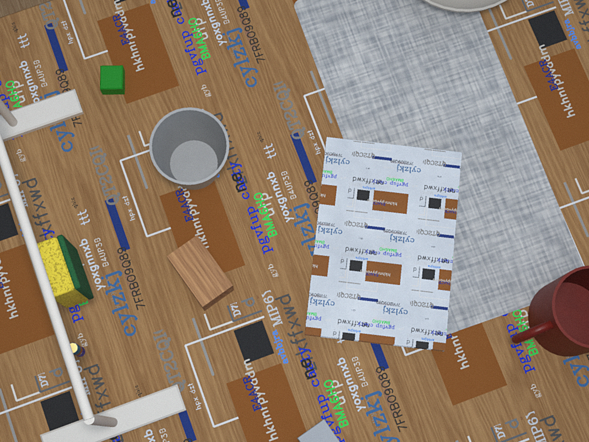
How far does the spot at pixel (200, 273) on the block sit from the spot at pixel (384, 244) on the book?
~21.2 centimetres.
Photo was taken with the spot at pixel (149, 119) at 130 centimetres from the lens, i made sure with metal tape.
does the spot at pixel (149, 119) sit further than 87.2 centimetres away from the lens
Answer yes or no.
Yes.
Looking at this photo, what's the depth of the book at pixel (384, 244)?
~126.3 centimetres.
